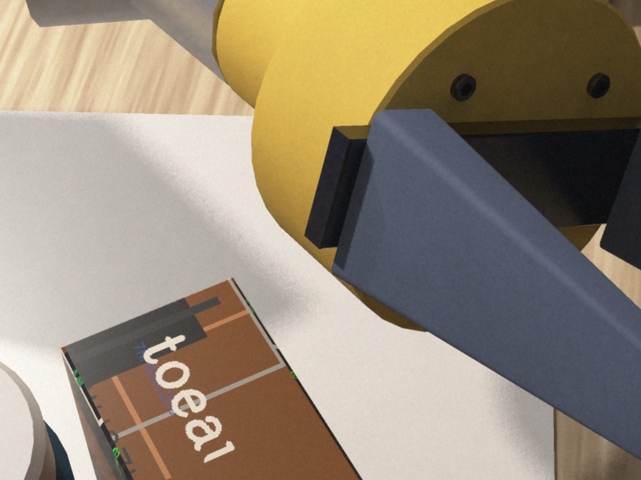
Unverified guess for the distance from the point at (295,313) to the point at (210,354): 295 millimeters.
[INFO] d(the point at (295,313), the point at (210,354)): 225 millimeters.
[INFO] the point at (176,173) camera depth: 560 millimeters.
